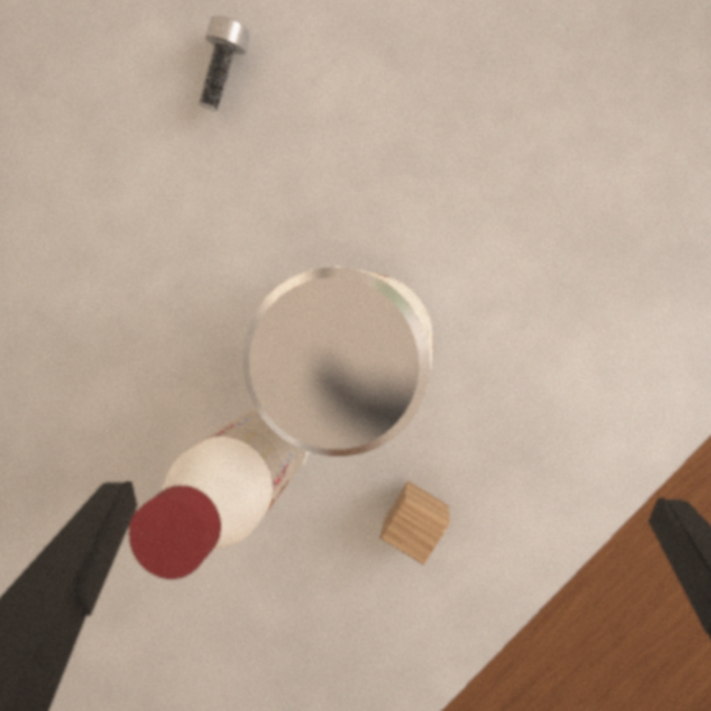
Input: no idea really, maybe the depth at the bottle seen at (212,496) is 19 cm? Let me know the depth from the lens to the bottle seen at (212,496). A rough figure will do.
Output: 22 cm.
